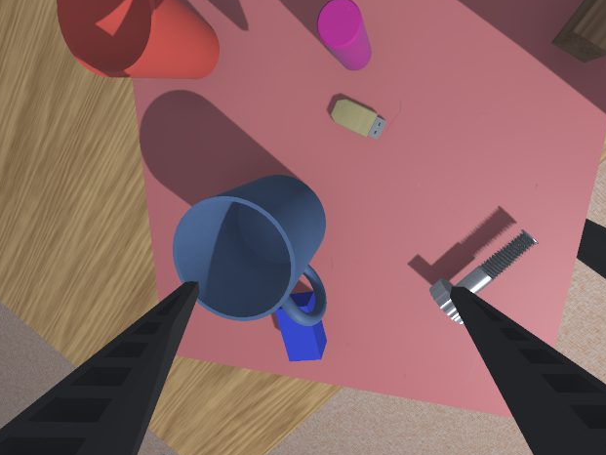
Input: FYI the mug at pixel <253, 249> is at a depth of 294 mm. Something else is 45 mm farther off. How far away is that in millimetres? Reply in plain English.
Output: That comes to 339 mm.
